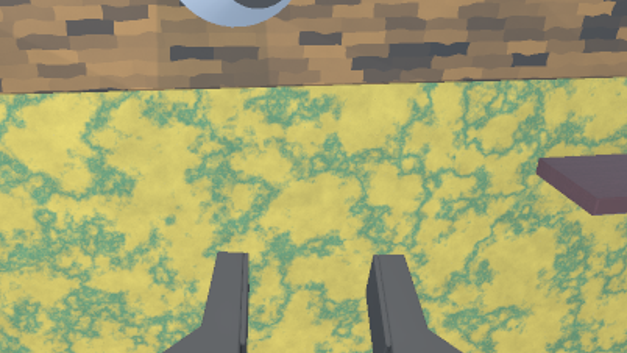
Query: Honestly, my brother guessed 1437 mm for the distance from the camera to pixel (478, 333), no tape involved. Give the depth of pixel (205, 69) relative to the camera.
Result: 434 mm
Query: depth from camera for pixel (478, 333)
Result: 1912 mm
